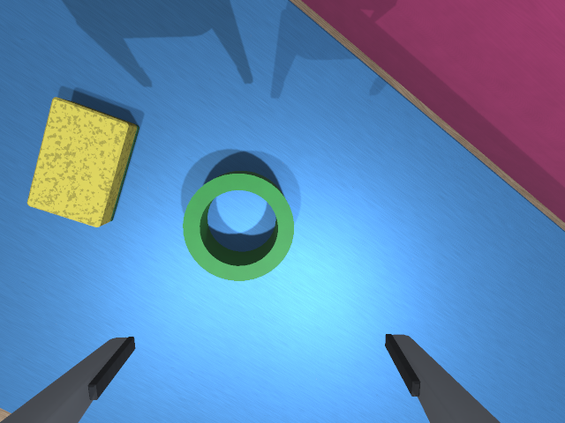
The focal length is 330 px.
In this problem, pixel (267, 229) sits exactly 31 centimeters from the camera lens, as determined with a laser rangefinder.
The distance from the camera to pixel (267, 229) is 31 centimeters.
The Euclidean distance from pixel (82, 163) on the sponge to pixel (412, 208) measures 29 centimeters.
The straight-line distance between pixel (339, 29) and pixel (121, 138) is 74 centimeters.
